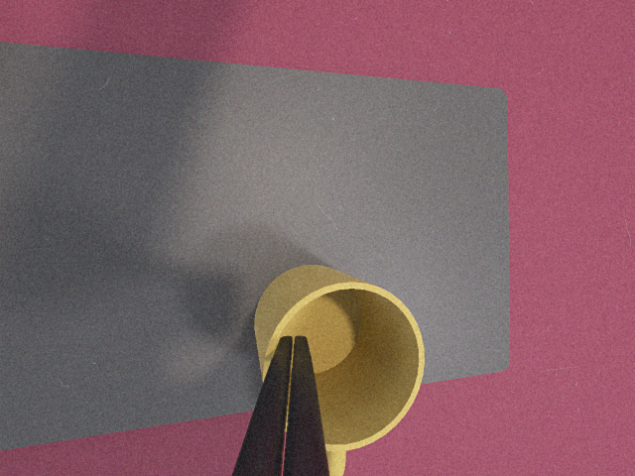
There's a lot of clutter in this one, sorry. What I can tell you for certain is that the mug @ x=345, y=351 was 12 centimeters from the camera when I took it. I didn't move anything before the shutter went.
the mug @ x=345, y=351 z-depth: 12 centimeters
